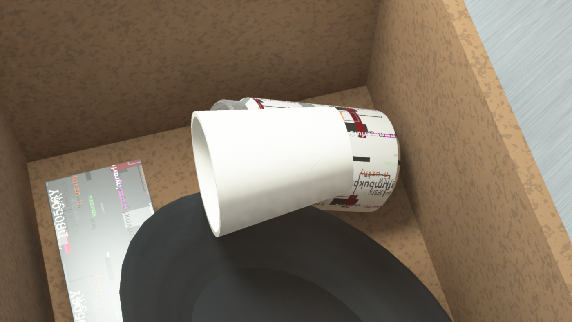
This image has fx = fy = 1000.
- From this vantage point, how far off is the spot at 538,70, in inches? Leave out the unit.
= 32.6
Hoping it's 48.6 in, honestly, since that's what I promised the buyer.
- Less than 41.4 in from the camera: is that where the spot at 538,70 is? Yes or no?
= Yes.
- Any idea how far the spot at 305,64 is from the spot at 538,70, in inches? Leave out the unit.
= 8.1
